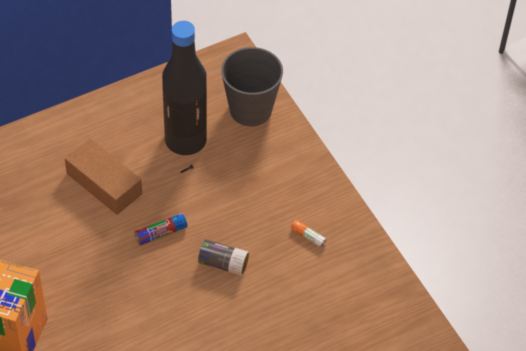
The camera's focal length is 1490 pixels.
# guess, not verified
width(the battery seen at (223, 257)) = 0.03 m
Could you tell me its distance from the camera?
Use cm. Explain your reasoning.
Actual size ~ 3.2 cm
Edge pixels: (220, 268), (226, 245)
Apparent size = sqrt((226 - 220)**2 + (268 - 245)**2) = 24 px
Distance from the camera = focal length * actual size / apparent size = 1490 * 3.2 / 24 = 198.7 cm
